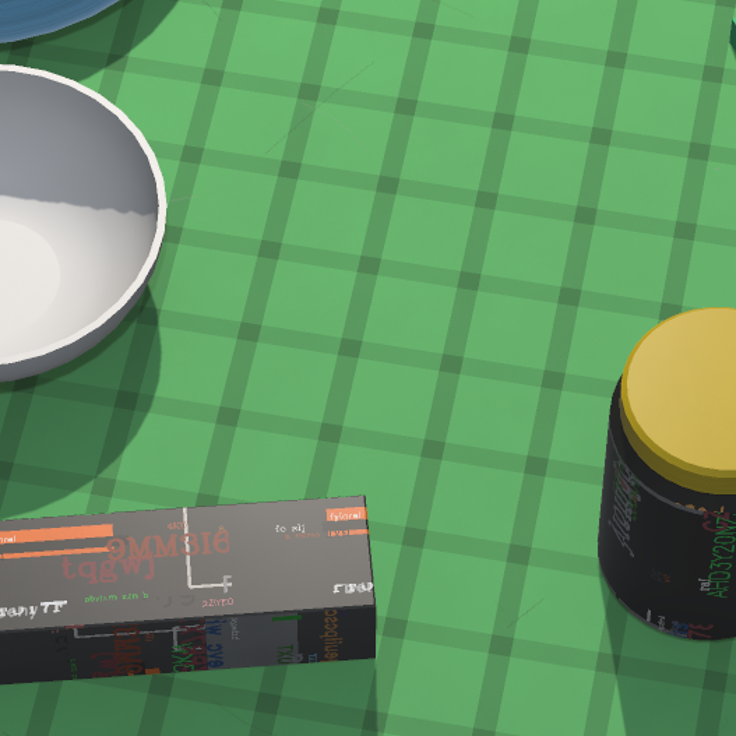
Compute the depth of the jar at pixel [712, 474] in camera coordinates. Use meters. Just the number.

1.42

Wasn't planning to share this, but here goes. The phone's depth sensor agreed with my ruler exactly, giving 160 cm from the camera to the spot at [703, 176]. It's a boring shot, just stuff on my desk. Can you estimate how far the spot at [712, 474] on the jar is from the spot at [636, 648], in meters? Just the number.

0.11

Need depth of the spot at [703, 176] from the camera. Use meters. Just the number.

1.6

